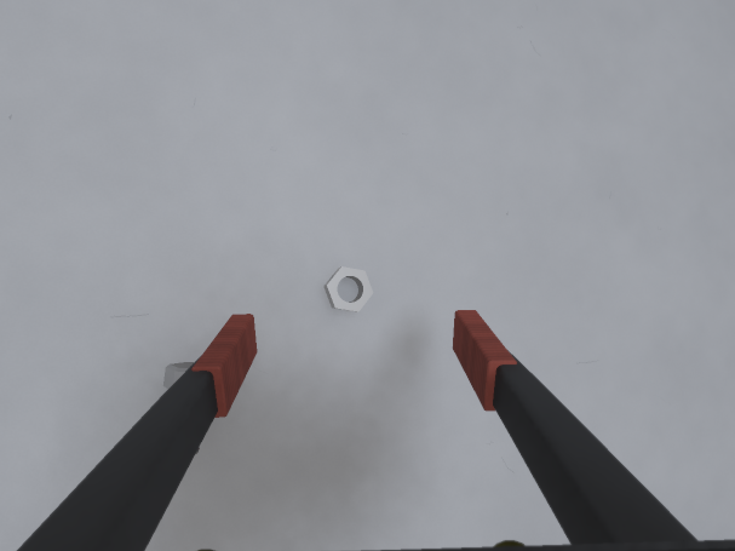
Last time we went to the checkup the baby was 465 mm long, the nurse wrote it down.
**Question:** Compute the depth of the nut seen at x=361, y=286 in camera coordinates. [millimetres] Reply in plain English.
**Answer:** 184 mm from the camera.

